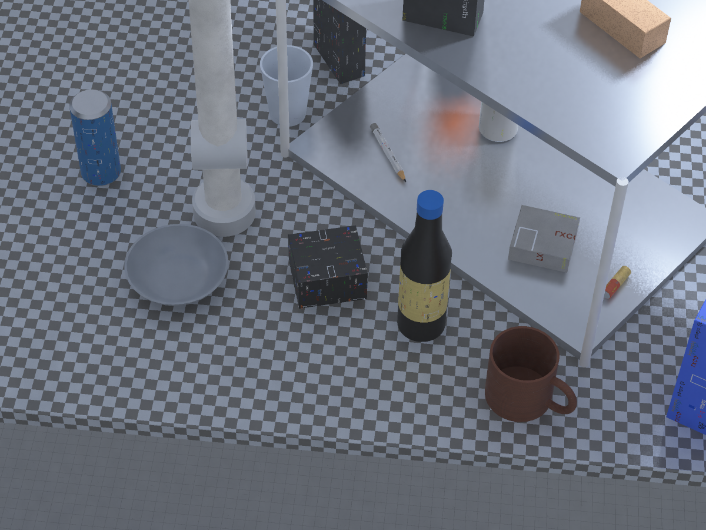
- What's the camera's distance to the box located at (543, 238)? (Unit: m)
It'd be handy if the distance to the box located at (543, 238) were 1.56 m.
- 2.06 m
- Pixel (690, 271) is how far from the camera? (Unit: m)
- 2.08 m
